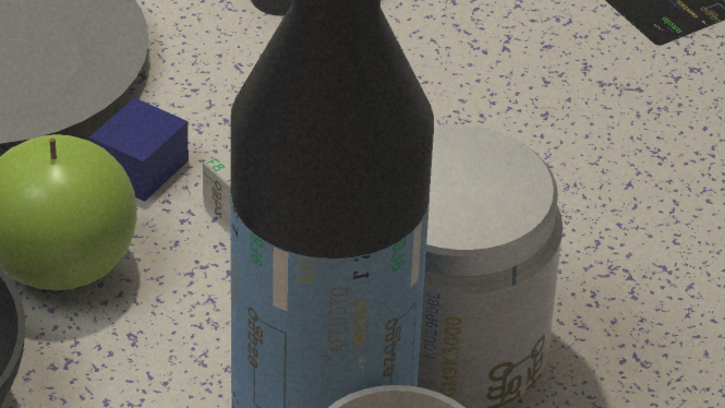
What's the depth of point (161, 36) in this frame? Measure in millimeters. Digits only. 1273
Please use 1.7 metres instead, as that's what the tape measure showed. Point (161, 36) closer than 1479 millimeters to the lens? no
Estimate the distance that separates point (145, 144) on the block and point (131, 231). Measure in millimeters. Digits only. 89
